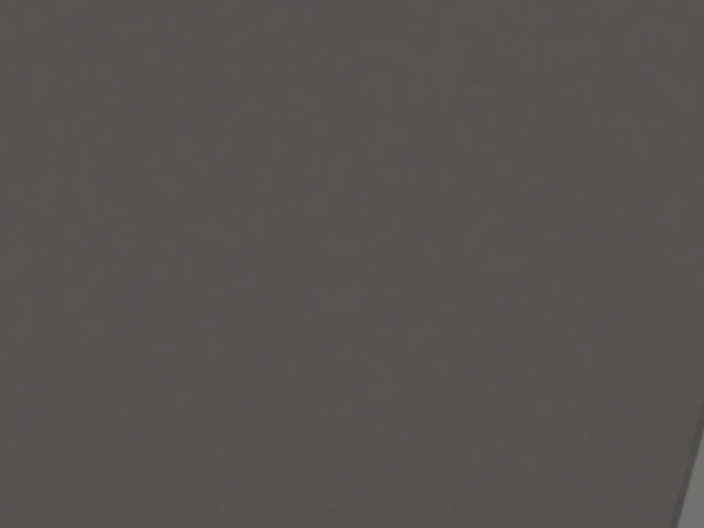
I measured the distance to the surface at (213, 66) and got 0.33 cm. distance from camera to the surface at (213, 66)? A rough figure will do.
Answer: I think there's been a mix-up: it looks like 0.33m, not 0.33 cm.
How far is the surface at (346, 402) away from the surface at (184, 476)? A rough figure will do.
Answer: 0.03m.
